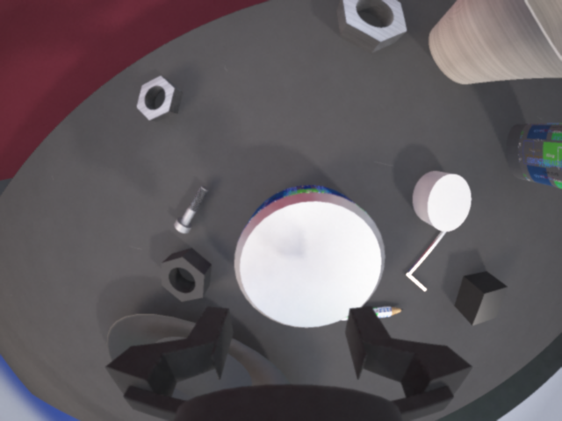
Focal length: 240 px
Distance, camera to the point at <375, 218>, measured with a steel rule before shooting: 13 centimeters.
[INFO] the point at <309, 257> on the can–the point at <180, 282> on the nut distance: 8.6 centimeters
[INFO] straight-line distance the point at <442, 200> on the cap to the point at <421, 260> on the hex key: 4.4 centimeters
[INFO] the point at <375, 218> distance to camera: 13 centimeters
